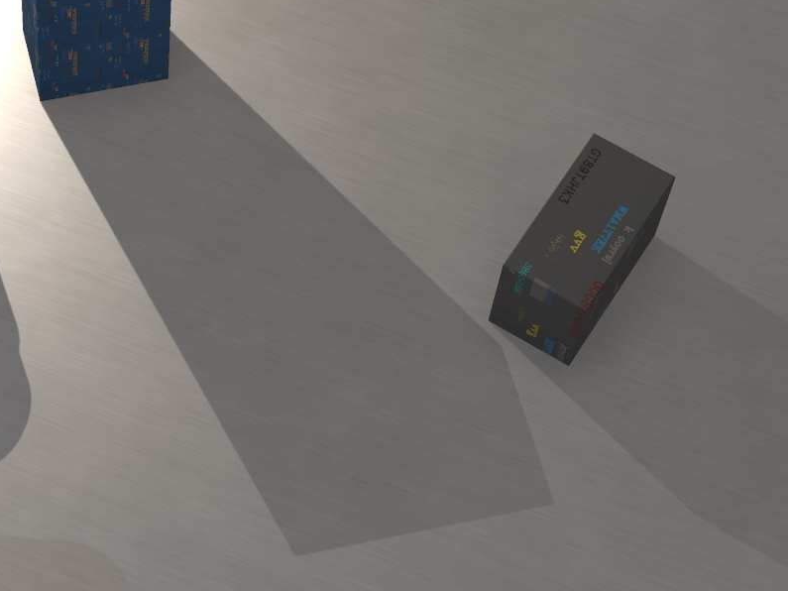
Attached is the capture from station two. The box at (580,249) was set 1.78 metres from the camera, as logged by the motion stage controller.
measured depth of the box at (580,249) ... 1.78 metres
